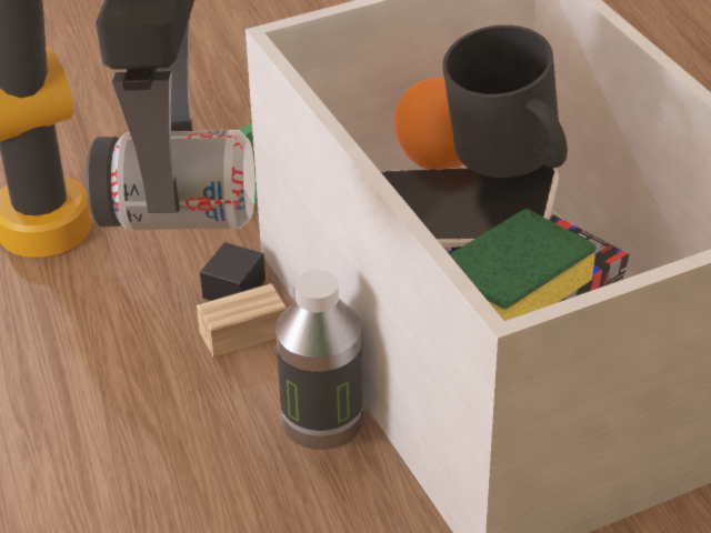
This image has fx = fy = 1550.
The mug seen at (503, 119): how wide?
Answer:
~7.8cm
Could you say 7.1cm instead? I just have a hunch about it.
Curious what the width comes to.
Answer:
~7.8cm
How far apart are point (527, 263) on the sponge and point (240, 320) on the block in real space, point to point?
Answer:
~25.4cm
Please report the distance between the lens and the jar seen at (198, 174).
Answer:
~92.5cm
